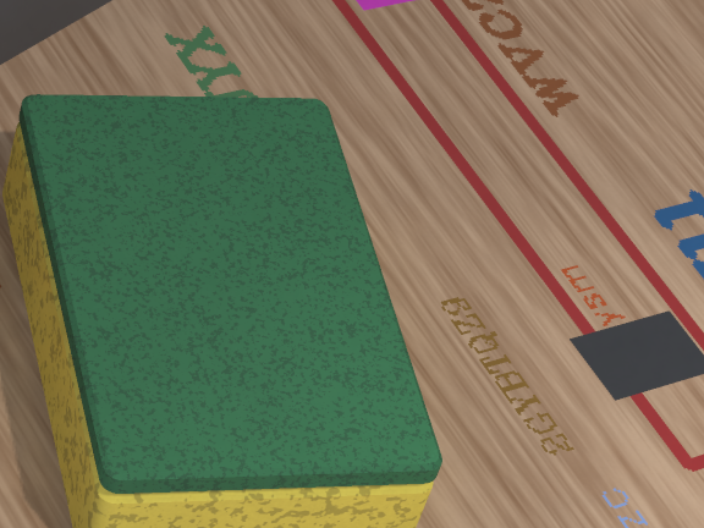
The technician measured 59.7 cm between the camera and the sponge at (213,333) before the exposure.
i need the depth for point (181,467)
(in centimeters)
56.9 cm

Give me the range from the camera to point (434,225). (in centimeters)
68.4 cm

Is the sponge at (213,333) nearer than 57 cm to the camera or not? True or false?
False

